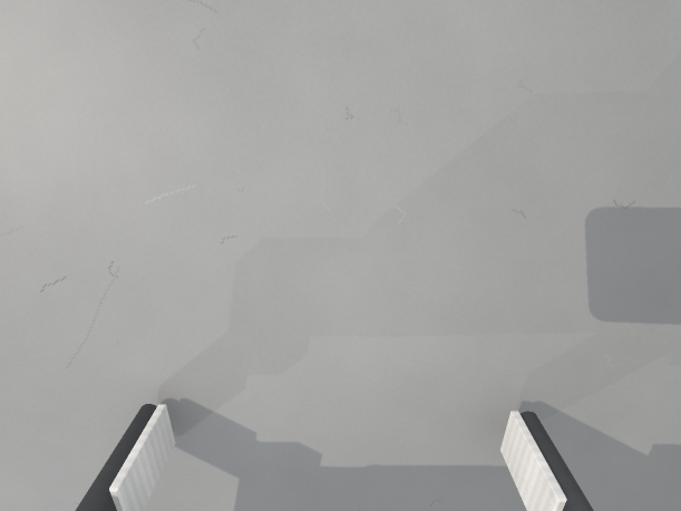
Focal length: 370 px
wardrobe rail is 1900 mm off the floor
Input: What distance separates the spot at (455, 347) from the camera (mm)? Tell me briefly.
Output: 112 mm or so.
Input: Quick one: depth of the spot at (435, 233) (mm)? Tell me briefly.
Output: 104 mm.
